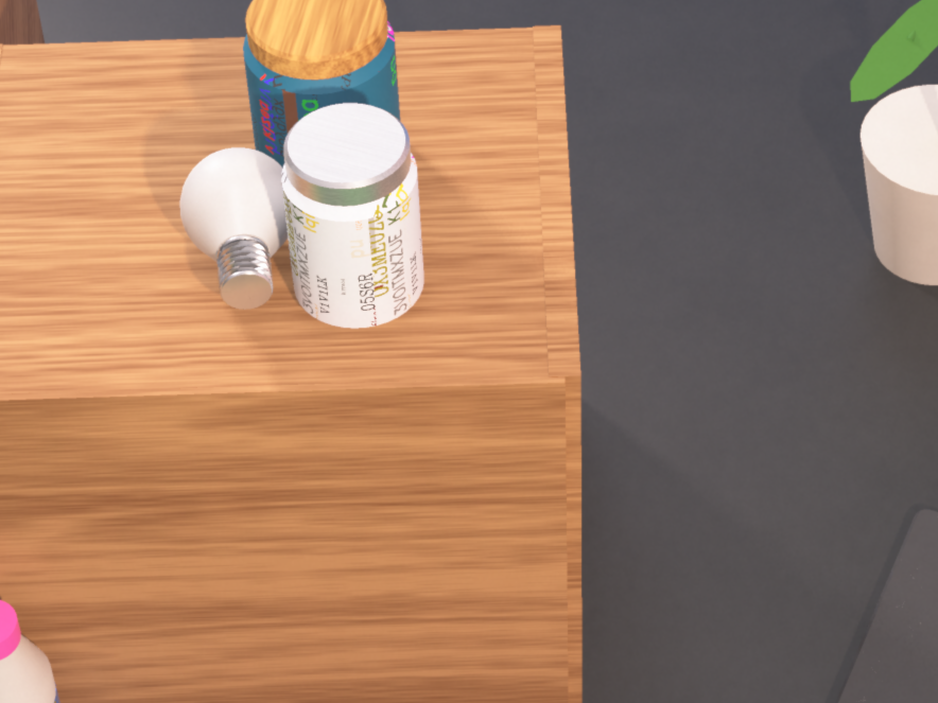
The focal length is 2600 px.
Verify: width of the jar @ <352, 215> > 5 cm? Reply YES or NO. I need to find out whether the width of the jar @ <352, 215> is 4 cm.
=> YES
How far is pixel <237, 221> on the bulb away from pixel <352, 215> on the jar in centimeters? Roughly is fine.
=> 8 cm
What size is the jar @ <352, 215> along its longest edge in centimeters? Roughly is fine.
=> 11 cm
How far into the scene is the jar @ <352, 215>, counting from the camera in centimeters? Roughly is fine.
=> 119 cm
